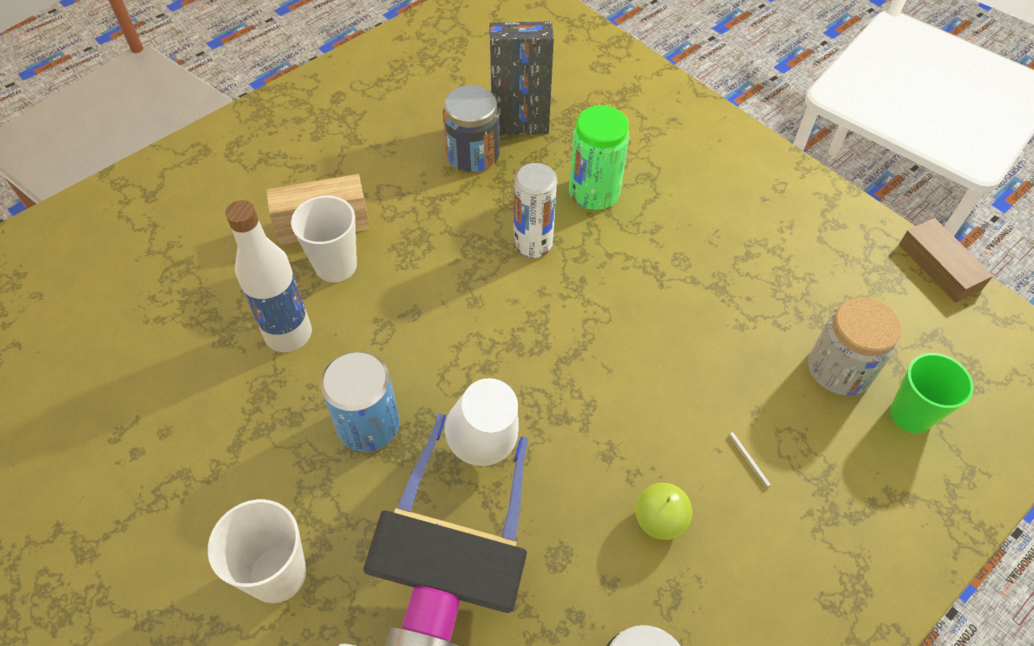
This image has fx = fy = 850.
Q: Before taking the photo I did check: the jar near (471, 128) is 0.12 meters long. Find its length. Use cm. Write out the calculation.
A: Real span: about 12.0 cm (your figure)
No estimate is needed, so the answer is 12.0 cm.
